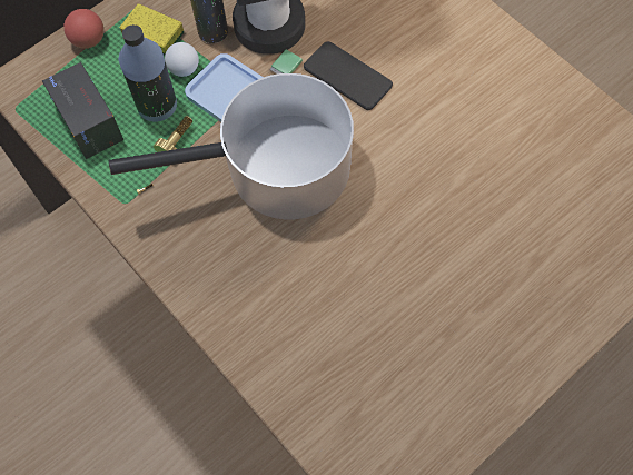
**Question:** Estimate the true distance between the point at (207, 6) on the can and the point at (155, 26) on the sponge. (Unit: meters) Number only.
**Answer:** 0.13

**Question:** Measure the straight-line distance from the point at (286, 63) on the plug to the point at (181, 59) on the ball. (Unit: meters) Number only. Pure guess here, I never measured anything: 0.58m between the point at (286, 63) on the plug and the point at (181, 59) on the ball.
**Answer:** 0.18

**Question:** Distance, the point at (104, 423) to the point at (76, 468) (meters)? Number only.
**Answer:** 0.12

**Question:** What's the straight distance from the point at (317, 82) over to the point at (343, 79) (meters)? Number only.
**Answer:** 0.13

